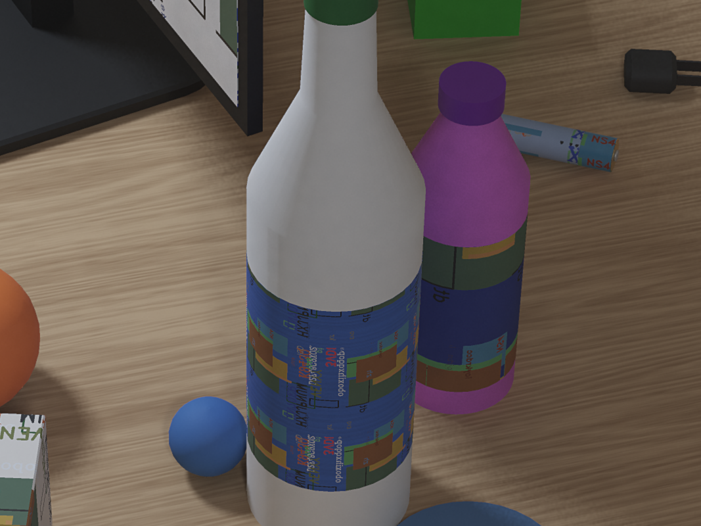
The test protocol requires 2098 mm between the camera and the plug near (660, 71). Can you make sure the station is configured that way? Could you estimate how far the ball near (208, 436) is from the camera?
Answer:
Looks like 1353 mm.
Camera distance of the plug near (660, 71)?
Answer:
It's about 1587 mm away.
